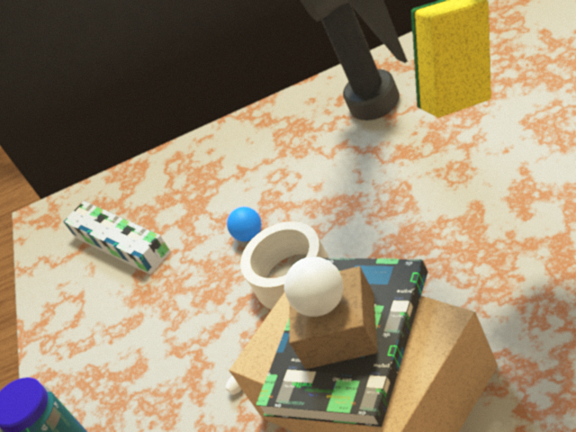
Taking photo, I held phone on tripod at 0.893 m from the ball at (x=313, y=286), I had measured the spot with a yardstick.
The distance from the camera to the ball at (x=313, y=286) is 0.893 m.
